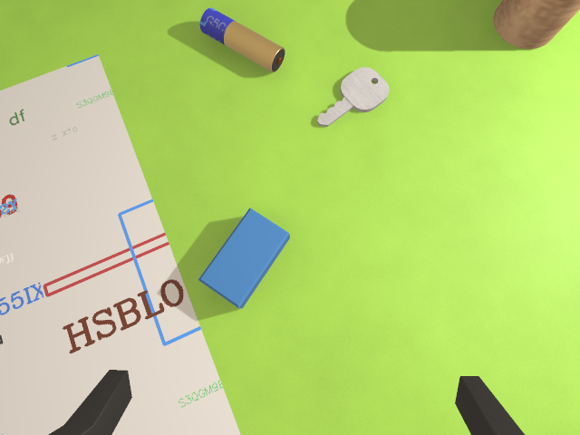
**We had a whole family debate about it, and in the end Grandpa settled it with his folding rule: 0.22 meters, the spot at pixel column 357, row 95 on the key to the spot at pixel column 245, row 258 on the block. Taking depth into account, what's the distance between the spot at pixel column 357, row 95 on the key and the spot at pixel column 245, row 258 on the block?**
0.22 meters

